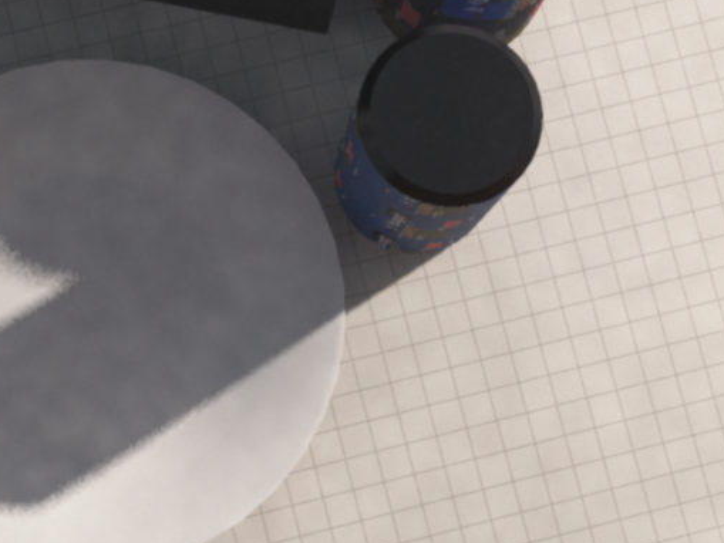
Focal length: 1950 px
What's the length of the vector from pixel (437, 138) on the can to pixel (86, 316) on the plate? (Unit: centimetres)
18.1
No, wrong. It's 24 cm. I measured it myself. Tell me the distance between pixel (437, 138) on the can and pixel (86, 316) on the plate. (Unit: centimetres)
24
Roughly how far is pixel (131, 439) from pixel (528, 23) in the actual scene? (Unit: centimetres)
31.2
